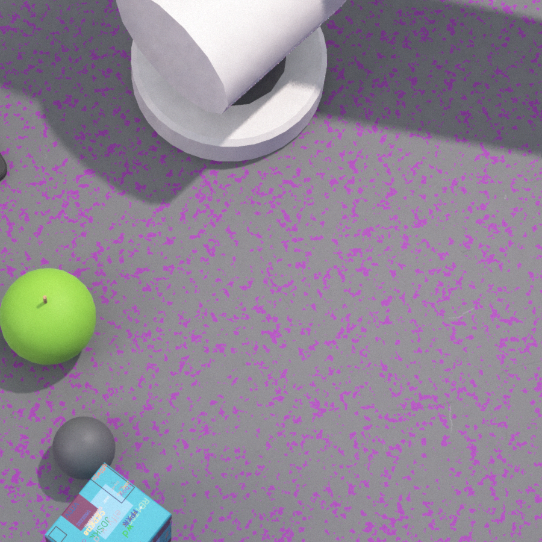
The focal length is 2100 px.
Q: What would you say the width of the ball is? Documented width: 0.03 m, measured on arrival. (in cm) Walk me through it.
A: Physical span ≈ 3.0 cm (from the question)
Answer: 3.0 cm
